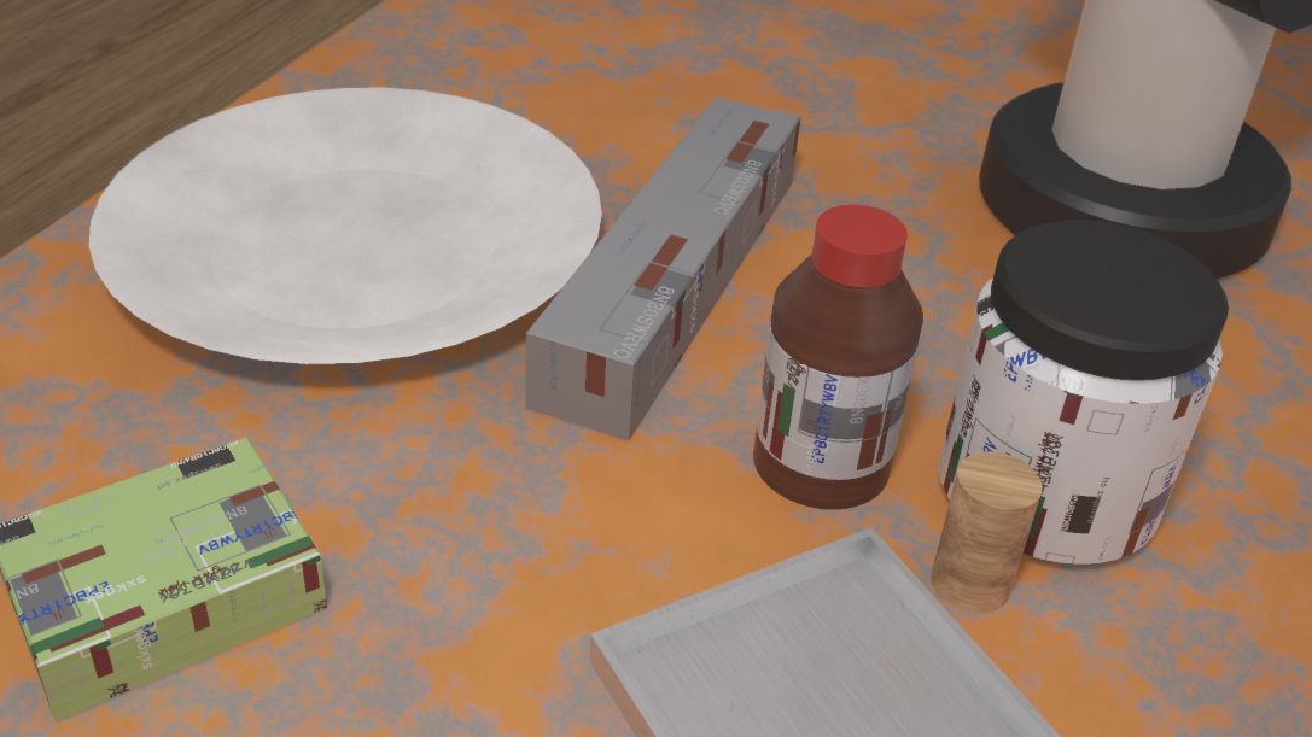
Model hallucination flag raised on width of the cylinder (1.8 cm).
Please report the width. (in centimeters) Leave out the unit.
2.5
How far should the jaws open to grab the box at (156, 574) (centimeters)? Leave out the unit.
8.8
